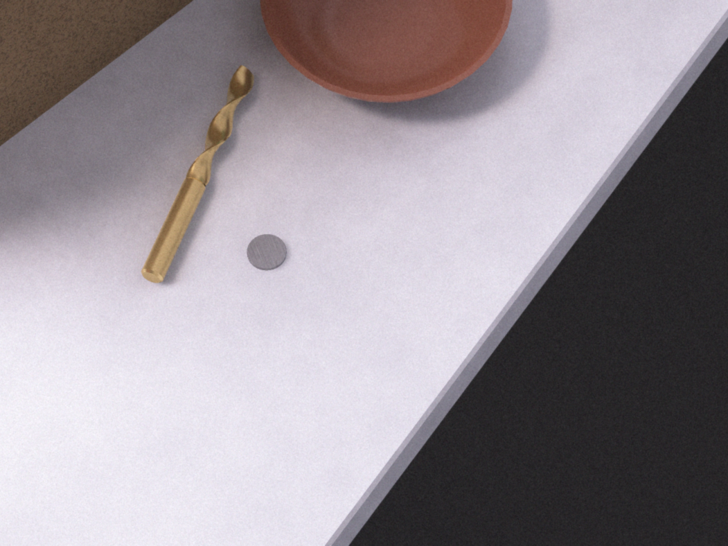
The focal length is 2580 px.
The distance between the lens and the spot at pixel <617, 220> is 2220 mm.
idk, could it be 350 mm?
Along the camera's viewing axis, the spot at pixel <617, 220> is 2220 mm out.
